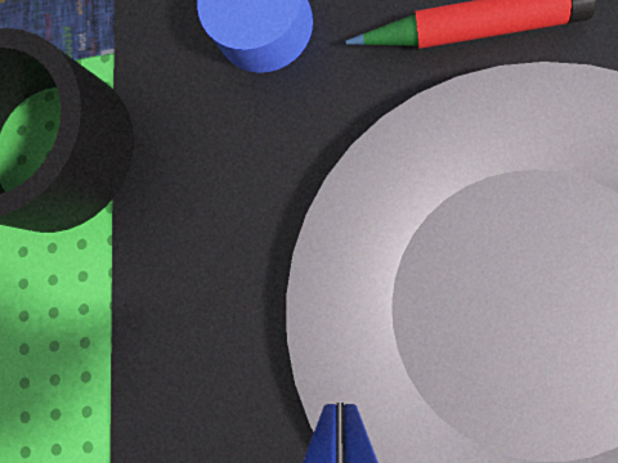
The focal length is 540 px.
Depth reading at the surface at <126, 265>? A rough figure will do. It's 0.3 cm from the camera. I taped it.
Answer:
I think there's been a mix-up: it looks like 0.3 metres, not 0.3 cm.
